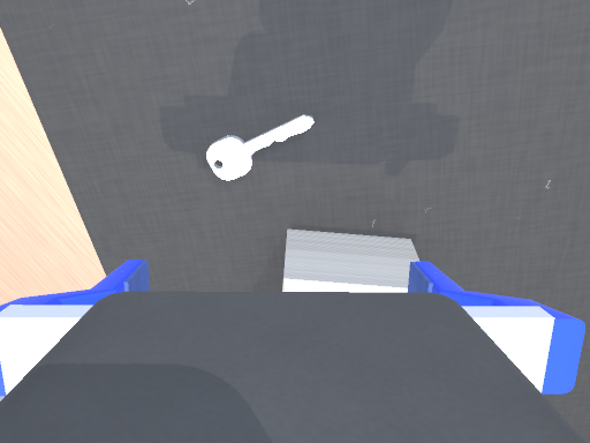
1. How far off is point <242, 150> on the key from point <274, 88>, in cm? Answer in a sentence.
The 3D distance between point <242, 150> on the key and point <274, 88> comes to 3cm.
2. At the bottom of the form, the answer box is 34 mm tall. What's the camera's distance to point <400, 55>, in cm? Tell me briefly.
Along the camera's viewing axis, point <400, 55> is 17.4cm out.
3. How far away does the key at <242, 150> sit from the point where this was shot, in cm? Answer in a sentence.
In camera coordinates, the key at <242, 150> has a depth of 19cm.
